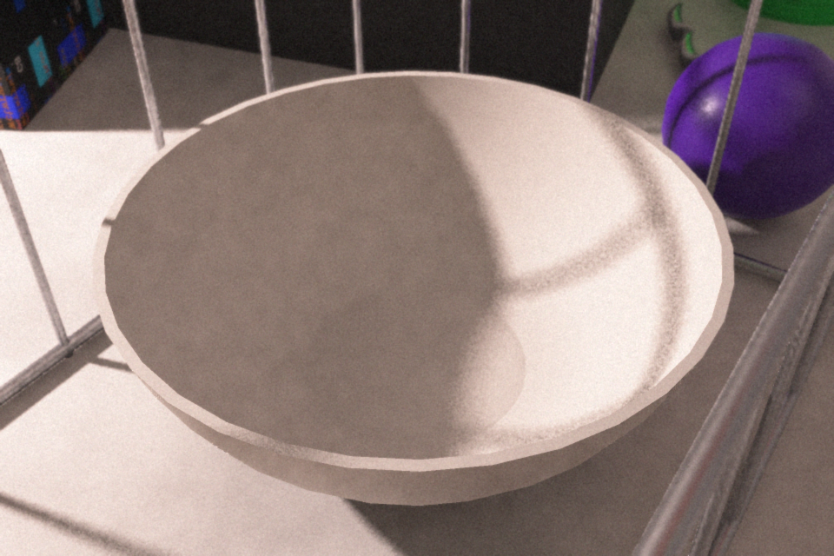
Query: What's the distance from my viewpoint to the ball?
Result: Its depth is about 0.302 m.
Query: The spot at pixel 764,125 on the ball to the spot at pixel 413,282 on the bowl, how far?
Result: They're about 0.128 m apart.
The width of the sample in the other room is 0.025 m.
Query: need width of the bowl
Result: I'd put it at 0.16 m.
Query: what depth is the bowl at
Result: 0.313 m from the camera.
